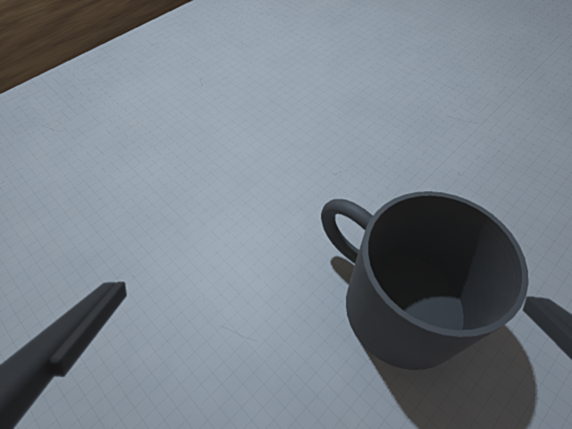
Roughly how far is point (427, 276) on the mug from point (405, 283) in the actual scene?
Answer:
18 mm
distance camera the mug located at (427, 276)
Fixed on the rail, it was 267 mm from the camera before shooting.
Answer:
267 mm
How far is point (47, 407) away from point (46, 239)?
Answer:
130 mm
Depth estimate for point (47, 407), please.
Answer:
231 mm
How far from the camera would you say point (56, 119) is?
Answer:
377 mm
